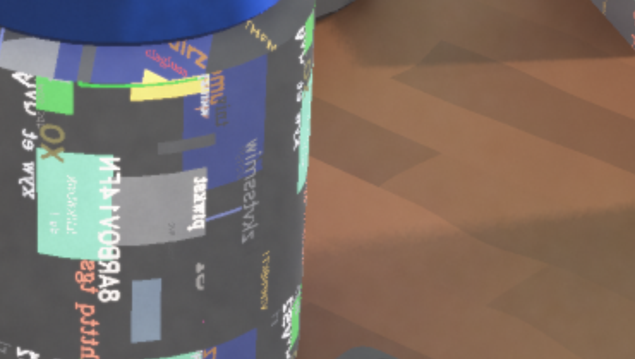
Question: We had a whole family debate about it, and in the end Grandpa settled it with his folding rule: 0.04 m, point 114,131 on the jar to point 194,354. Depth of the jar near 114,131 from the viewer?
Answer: Approx. 0.37 m

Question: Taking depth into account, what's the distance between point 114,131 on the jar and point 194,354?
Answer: 0.04 m

